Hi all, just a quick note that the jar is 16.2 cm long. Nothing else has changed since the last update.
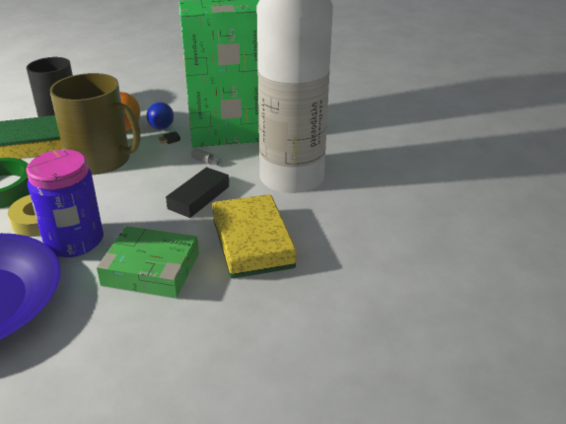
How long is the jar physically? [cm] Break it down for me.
Actual size = 16.2 cm (your figure)
No estimate is needed, so the answer is 16.2 cm.
